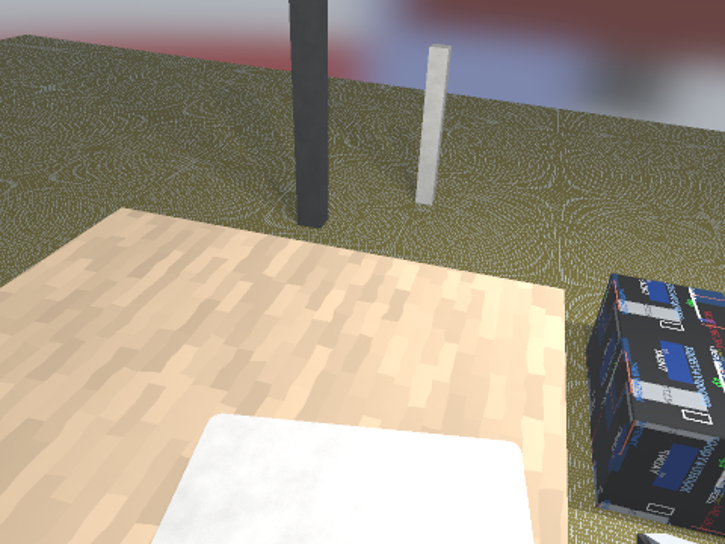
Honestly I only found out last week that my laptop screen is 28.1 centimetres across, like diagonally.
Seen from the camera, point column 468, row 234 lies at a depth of 258 centimetres.
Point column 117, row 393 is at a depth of 59.2 centimetres.
